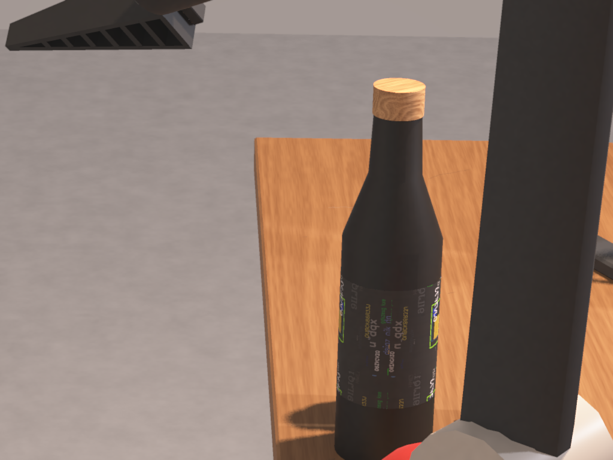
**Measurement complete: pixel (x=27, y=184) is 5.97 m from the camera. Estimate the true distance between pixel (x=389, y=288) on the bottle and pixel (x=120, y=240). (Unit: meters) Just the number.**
3.94

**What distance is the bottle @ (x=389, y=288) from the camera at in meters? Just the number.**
1.69

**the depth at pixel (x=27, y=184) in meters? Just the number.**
5.97

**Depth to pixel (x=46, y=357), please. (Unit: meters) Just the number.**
4.9

